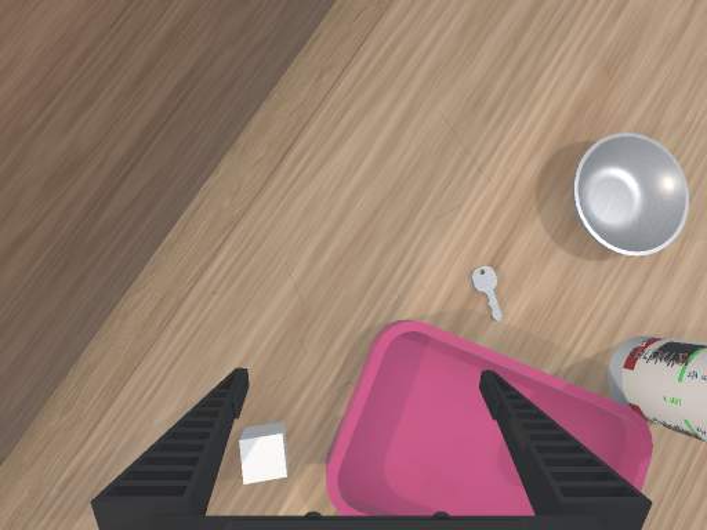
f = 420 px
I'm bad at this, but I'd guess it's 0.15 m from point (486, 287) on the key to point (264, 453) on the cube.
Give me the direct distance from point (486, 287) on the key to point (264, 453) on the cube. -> Around 0.196 m.
